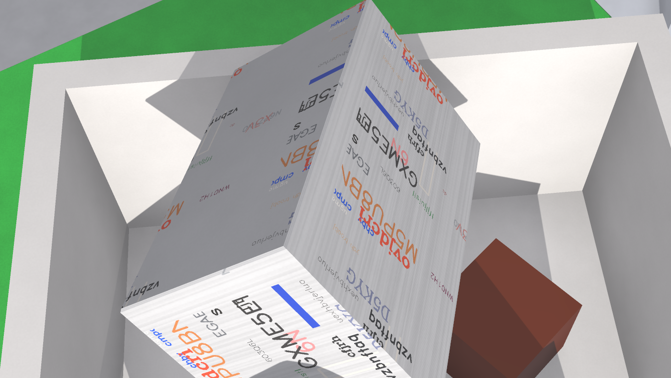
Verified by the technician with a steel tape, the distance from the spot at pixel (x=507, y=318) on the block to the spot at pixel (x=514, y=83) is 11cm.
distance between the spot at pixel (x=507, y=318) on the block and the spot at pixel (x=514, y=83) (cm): 11
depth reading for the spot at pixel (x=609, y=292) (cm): 49.9
